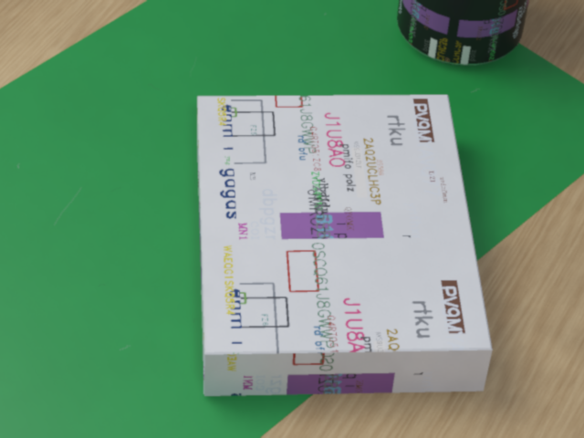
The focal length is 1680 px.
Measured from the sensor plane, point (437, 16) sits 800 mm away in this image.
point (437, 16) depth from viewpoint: 800 mm
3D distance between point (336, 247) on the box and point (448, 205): 55 mm
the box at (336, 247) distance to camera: 700 mm
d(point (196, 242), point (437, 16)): 166 mm
